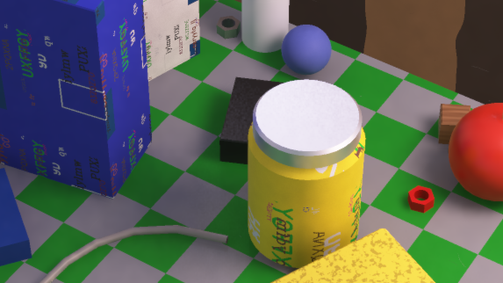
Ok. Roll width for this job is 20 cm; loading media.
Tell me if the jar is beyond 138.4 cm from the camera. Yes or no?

No

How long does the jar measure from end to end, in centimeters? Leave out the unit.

12.1

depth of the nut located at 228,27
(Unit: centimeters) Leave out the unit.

114.9

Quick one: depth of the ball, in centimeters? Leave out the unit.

110.2

